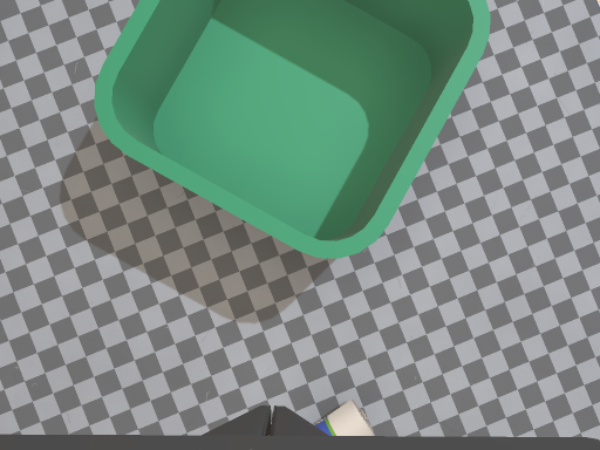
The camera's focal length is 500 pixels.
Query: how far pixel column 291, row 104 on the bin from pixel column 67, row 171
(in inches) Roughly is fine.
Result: 5
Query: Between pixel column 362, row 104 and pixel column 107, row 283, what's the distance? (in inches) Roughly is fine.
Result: 7
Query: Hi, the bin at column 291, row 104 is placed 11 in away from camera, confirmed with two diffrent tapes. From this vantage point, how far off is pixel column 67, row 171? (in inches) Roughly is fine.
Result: 11
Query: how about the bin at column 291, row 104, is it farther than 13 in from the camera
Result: Nope.
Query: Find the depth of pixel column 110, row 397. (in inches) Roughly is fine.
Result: 11
